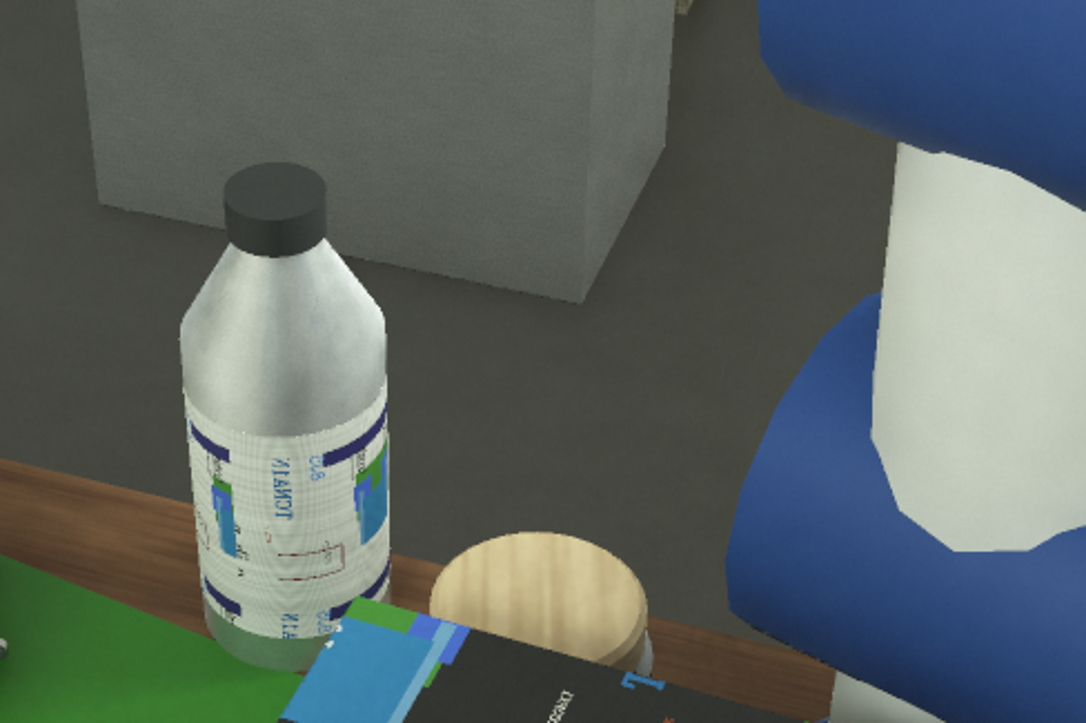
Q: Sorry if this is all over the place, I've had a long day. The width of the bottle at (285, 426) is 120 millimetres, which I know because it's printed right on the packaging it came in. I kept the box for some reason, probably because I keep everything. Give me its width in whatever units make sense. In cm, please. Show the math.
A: Actual size ≈ 12.0 cm, as given
No estimate is needed, so the answer is 12.0 cm.
